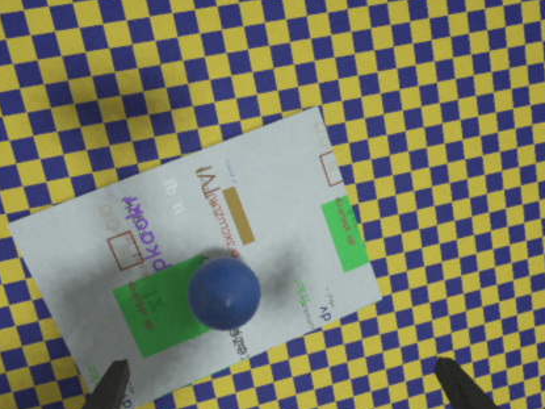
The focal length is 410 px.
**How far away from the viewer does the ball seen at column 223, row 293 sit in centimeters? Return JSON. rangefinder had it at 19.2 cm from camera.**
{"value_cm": 19.2}

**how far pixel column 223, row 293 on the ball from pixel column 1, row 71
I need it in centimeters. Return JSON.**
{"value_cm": 16}

